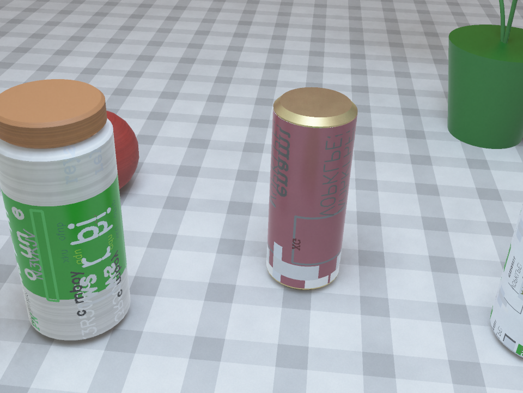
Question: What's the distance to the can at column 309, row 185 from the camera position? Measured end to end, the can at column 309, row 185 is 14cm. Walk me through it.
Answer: True size = 14.0 cm (from the question)
Edges: (305, 290), (316, 87)
Size in the image = sqrt((316 - 305)**2 + (290 - 87)**2) = 203 px
Focal length ~ 660 px
Distance from the camera = focal length * true size / size in the image = 660 * 14.0 / 203 = 45.5 cm
